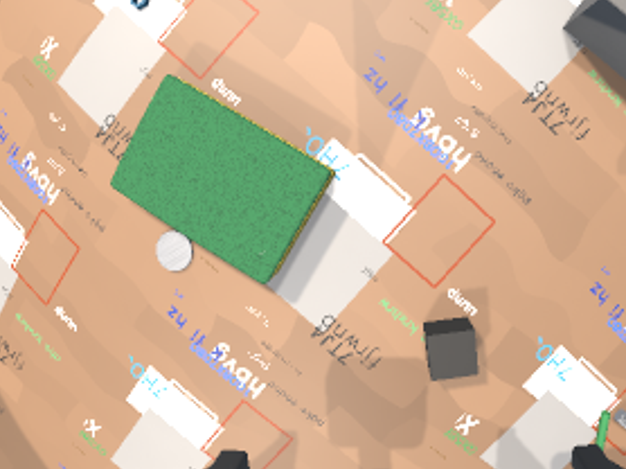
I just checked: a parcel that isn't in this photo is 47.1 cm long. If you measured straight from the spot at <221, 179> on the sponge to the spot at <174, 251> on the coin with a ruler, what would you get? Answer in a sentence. The direct distance between the spot at <221, 179> on the sponge and the spot at <174, 251> on the coin works out to 5.6 cm.
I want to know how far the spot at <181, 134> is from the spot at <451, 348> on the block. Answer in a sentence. The straight-line distance between the spot at <451, 348> on the block and the spot at <181, 134> is 16 cm.
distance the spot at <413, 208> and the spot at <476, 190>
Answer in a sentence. A string stretched from the spot at <413, 208> to the spot at <476, 190> would measure 3.2 cm.
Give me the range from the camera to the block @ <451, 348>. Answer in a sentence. Seen from the camera, the block @ <451, 348> lies at a depth of 22.8 cm.
